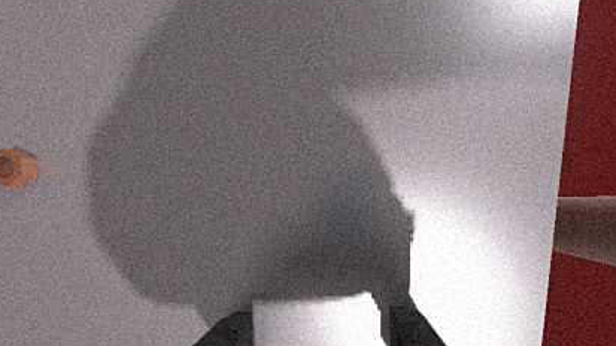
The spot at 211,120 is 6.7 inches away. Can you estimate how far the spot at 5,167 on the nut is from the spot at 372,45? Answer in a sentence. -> It comes to 7.2 inches.
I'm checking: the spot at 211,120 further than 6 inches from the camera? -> yes
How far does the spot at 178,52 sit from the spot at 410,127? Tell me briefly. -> 4.6 inches
